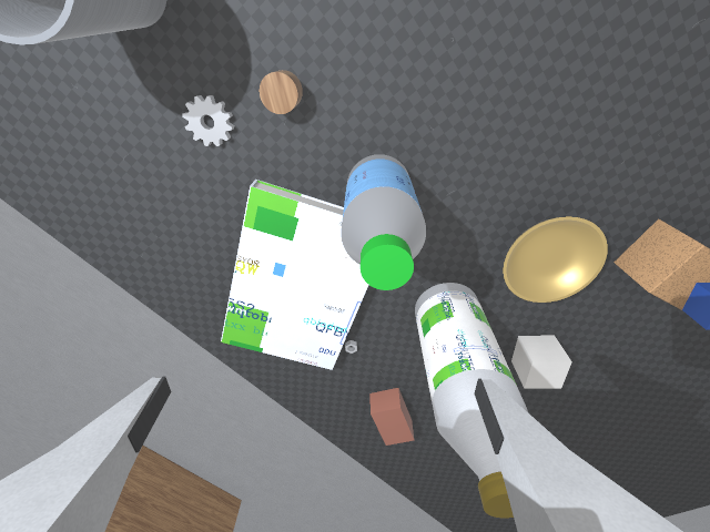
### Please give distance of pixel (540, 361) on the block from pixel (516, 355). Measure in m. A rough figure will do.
roughly 0.04 metres

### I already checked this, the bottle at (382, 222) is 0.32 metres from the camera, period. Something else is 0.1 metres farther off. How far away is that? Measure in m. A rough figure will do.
0.42 metres

